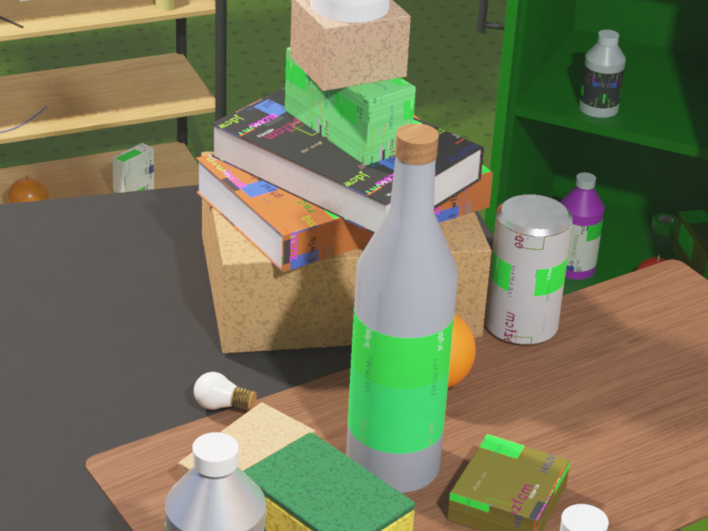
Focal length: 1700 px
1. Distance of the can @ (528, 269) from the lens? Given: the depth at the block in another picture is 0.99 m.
It's 1.46 m away.
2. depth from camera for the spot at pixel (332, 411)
That's 1.42 m.
